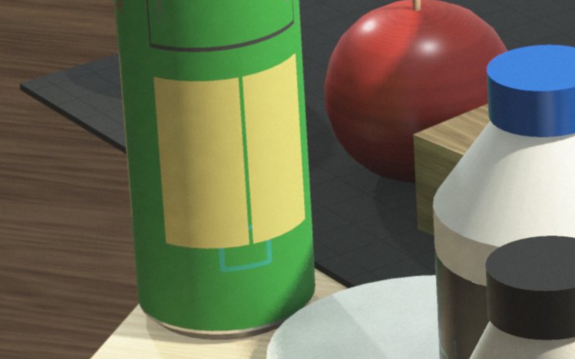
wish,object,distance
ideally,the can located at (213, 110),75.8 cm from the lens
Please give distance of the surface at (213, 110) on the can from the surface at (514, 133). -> Roughly 14.2 cm.
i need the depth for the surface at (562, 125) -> Estimated at 106.5 cm.
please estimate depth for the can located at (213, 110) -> Around 118.6 cm.
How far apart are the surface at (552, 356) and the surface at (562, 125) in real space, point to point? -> roughly 10.2 cm
